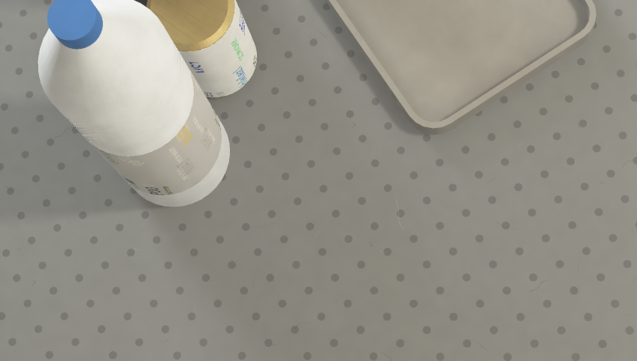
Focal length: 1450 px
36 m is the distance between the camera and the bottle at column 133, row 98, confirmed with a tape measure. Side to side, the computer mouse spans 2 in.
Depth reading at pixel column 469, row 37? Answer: 45 in.
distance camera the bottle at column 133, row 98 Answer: 36 m can't be right. It looks like about 36 in.
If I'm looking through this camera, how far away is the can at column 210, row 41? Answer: 41 in.
